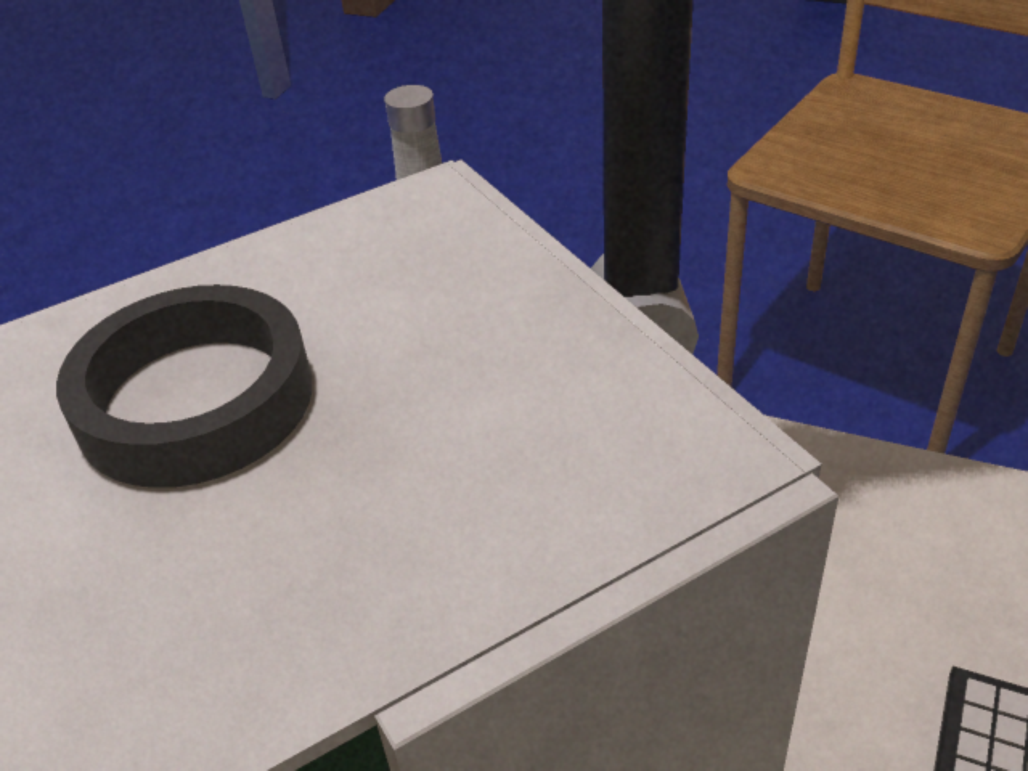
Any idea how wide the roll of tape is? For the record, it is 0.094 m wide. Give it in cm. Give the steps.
Real span ≈ 9.4 cm (your figure)
No estimate is needed, so the answer is 9.4 cm.
